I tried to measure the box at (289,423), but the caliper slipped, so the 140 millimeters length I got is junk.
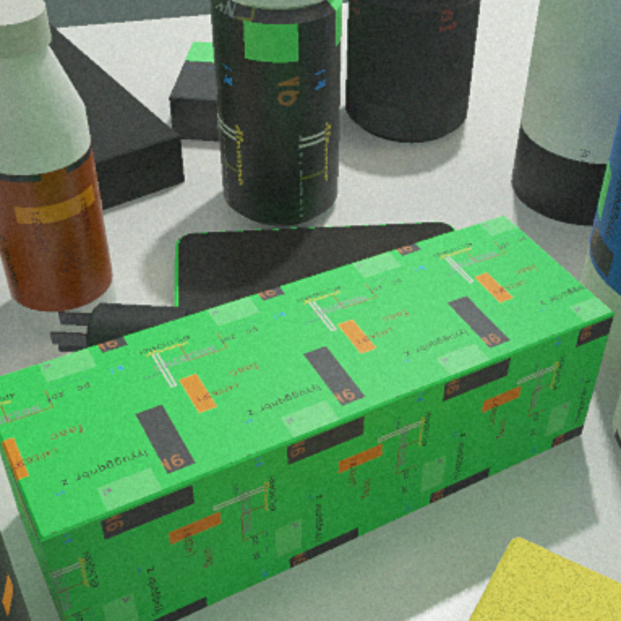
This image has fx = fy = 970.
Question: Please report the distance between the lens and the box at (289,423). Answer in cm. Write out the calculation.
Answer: Real size ≈ 21.5 cm
Edges: (25, 525), (599, 301)
Size in the image = √((599 - 25)² + (525 - 301)²) = 616 px
Depth = focal length × real size / size in the image = 970 × 21.5 / 616 = 33.9 cm
